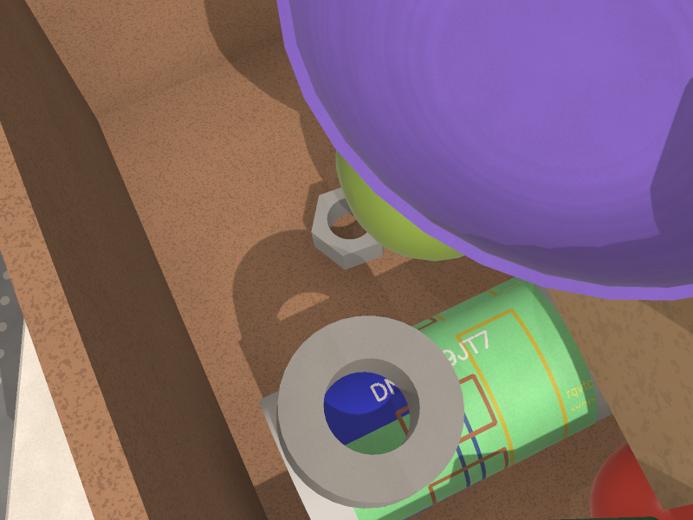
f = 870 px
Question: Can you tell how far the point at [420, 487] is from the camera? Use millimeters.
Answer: 279 mm

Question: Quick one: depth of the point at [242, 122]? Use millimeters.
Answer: 433 mm

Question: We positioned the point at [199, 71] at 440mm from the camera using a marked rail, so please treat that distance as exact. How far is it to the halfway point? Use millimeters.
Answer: 220 mm

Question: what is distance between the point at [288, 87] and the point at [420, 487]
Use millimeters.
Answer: 231 mm

